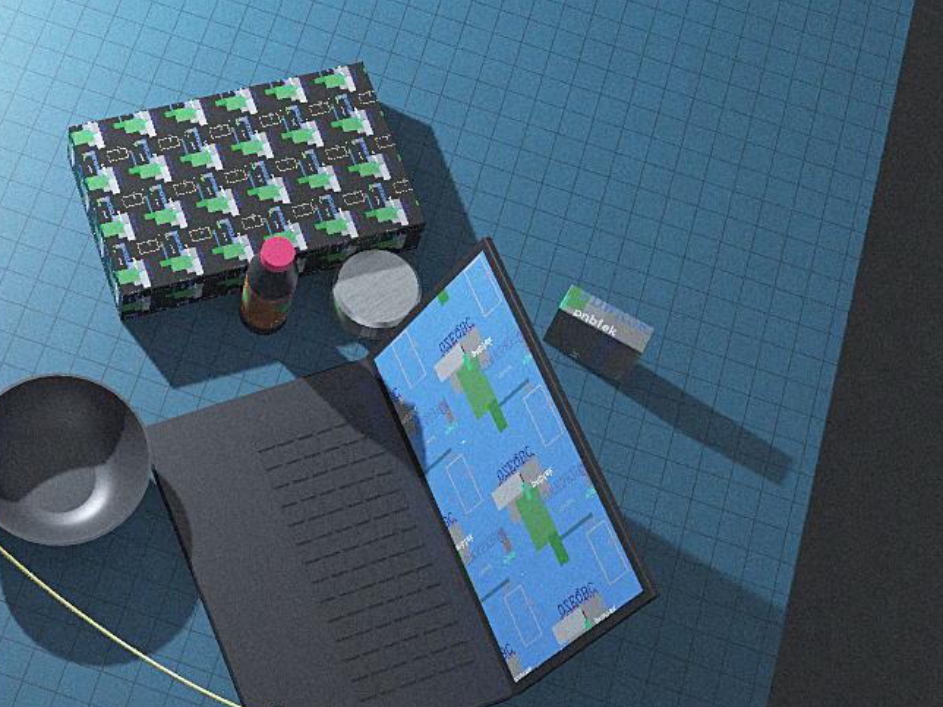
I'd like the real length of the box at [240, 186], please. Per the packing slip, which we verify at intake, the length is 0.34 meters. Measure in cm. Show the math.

Actual size = 34.0 cm (as stated)
Answer: 34.0 cm
